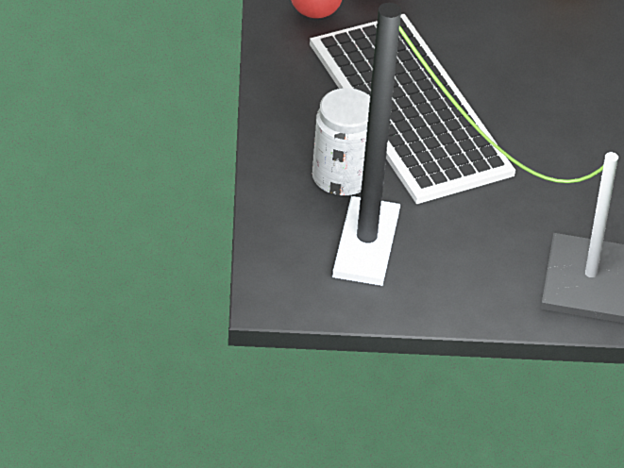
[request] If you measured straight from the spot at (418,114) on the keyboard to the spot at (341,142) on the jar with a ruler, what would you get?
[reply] 0.18 m
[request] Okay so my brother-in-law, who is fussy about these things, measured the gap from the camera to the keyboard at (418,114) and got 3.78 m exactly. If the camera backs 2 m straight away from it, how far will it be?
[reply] 5.78 m
